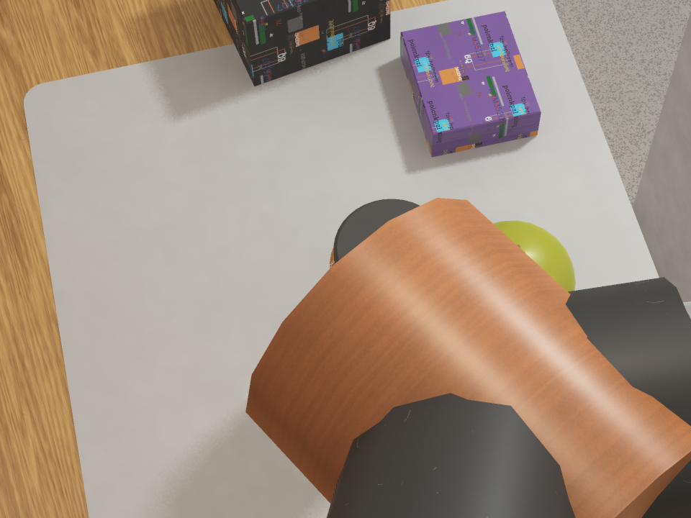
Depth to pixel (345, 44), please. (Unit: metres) I'd say 0.977 meters.
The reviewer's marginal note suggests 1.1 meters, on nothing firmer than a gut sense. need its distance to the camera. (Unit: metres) It's roughly 0.977 meters from the lens.
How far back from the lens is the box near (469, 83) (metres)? 0.939 meters.
